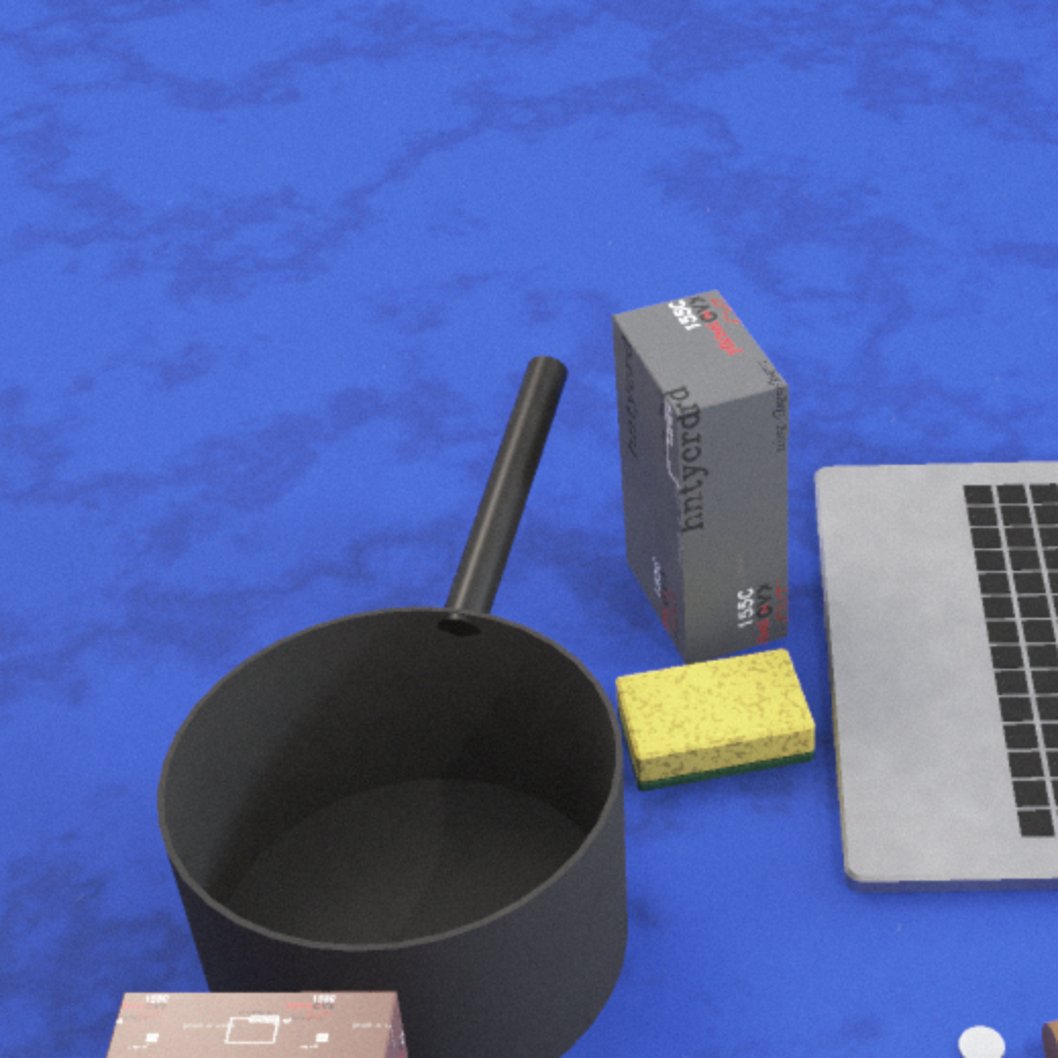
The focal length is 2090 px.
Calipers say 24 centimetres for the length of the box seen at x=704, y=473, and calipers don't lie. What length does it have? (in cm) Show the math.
True size ≈ 24.0 cm (your figure)
Answer: 24.0 cm
